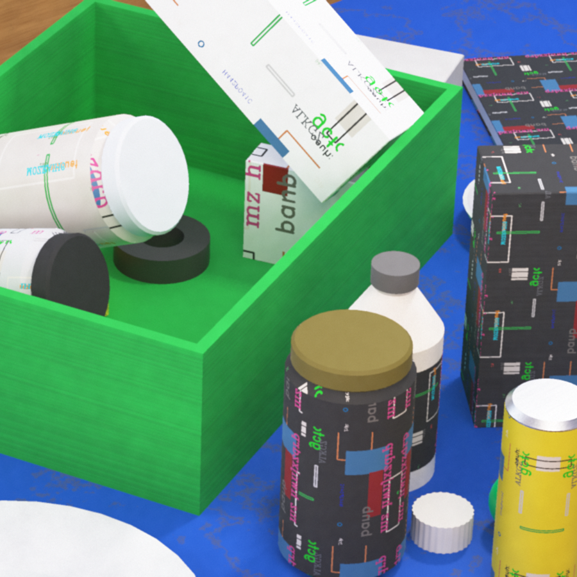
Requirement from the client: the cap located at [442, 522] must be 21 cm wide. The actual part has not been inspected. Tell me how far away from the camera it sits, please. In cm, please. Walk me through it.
Real span ≈ 3.8 cm
Endpoints: (411, 520), (472, 524)
Span in the image = sqrt((472 - 411)^2 + (524 - 520)^2) = 61 px
Focal length ≈ 3040 px
Depth = focal length * real span / span in the image = 3040 * 3.8 / 61 = 189.4 cm
